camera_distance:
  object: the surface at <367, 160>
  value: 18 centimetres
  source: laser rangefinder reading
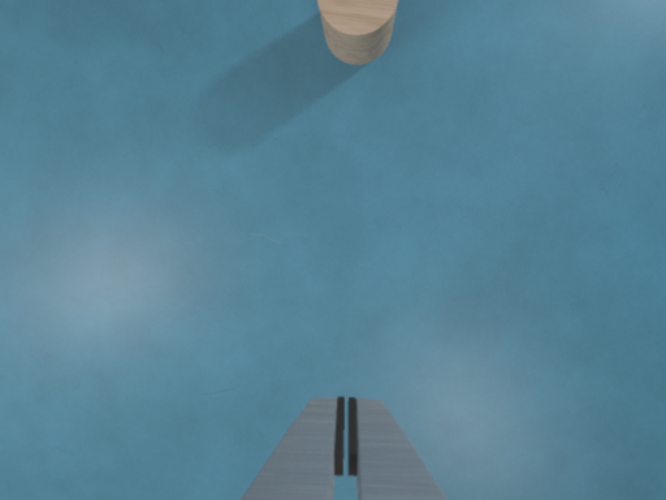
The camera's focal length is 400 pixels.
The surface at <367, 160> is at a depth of 18 centimetres.
